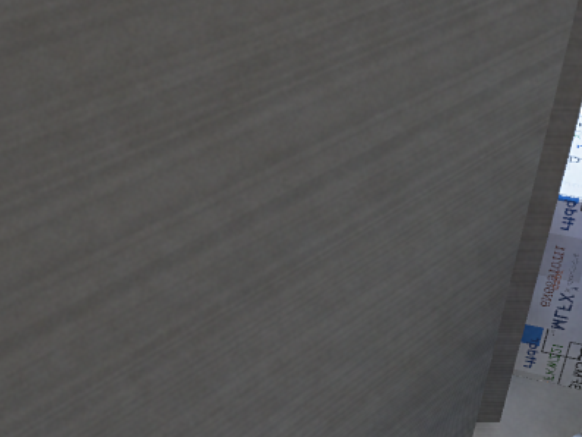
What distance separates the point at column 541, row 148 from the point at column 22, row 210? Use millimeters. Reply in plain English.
About 168mm apart.
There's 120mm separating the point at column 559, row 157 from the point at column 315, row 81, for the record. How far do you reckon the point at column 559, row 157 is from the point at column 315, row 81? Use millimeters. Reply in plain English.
Based on your figure, 120mm.
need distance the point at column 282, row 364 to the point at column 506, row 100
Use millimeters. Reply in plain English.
Straight line: 83mm.
